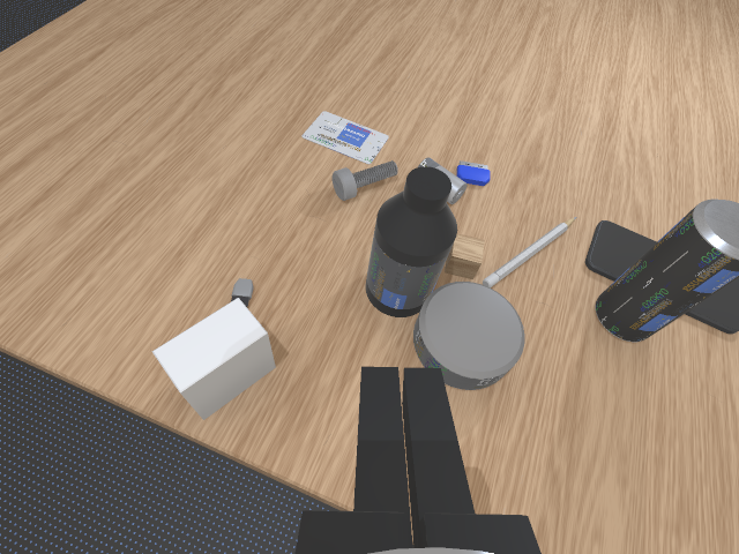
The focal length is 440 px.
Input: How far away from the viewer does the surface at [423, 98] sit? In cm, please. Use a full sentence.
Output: The surface at [423, 98] is at a depth of 55 cm.
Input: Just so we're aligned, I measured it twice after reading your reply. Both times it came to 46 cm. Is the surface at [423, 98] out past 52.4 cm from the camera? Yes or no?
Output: No
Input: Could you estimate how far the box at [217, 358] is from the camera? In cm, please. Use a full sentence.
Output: Relative to the camera, the box at [217, 358] sits at a depth of 23.2 cm.
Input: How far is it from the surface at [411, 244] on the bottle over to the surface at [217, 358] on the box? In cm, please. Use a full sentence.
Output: A string stretched from the surface at [411, 244] on the bottle to the surface at [217, 358] on the box would measure 12.3 cm.
